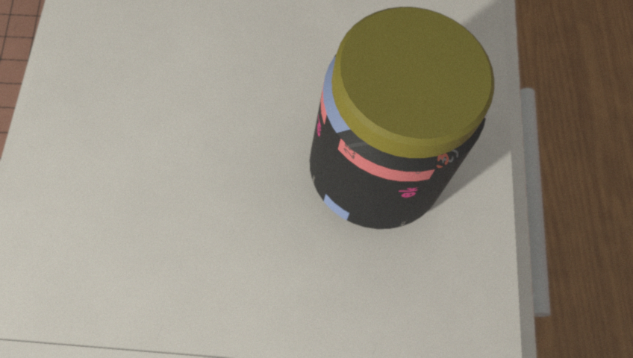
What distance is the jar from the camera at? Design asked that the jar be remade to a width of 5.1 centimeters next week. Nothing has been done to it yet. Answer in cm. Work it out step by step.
Actual span ≈ 6.6 cm
Endpoints: (321, 93), (474, 144)
Span in the image = √((474 - 321)² + (144 - 93)²) = 161 px
Focal length ≈ 690 px
Distance from the camera = focal length × actual span / span in the image = 690 × 6.6 / 161 = 28.3 cm
